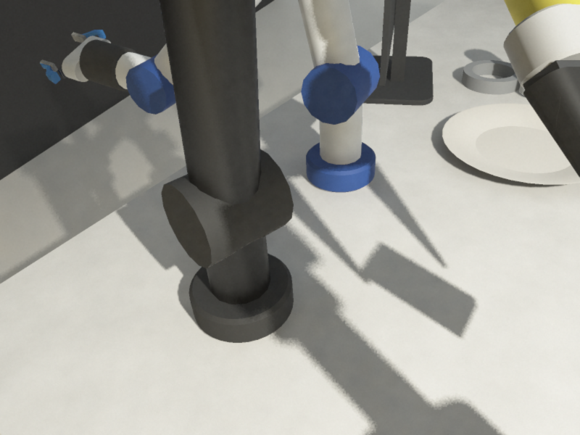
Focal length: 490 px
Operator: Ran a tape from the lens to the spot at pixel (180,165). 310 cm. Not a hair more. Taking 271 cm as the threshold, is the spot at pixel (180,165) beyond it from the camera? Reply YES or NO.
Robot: YES
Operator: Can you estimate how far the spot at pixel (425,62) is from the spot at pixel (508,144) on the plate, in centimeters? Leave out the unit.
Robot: 41
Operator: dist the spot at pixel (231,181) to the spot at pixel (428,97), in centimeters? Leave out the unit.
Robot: 73
